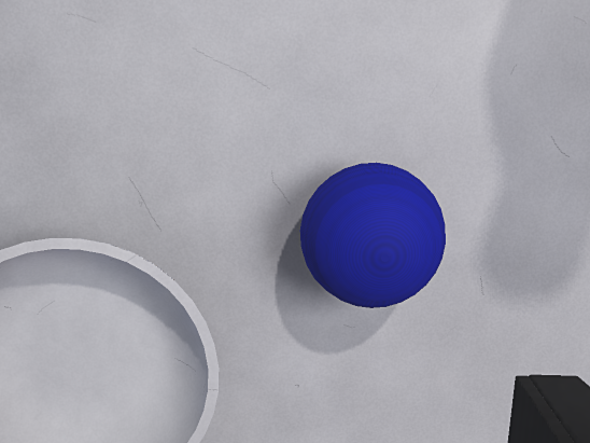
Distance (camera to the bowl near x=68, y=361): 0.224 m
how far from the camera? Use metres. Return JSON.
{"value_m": 0.224}
